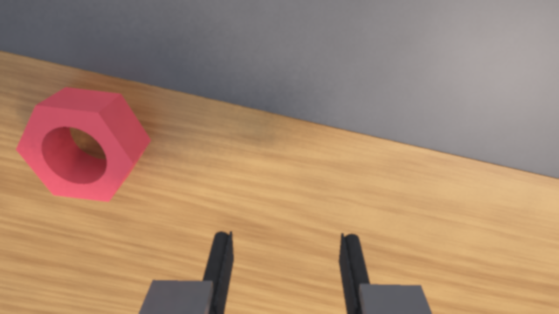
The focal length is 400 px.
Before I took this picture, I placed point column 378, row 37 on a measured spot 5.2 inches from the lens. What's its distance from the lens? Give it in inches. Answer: 5.2 inches
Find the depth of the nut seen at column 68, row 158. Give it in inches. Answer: 5.9 inches
